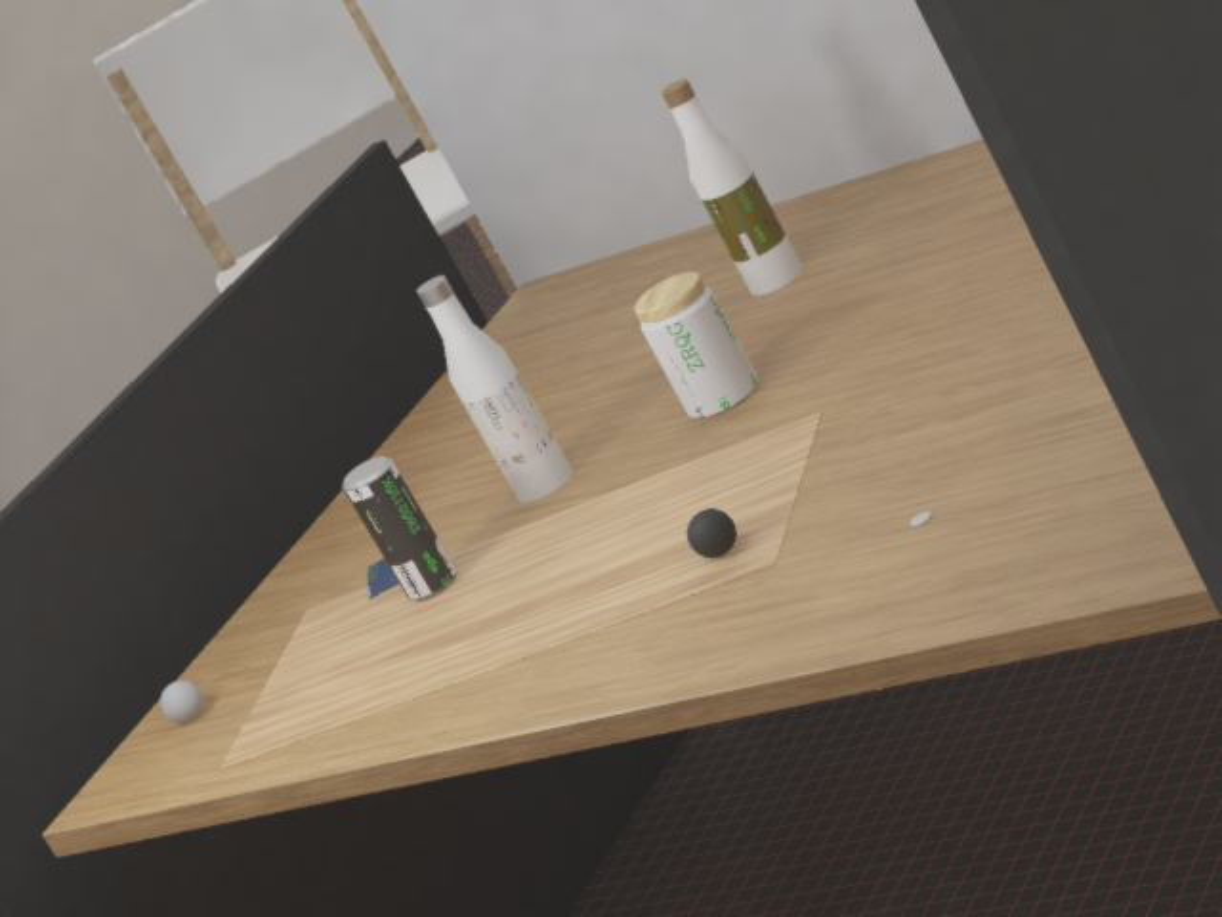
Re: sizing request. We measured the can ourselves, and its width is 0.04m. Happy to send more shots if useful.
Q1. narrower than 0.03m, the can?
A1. no

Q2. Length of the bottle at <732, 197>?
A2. 0.19m

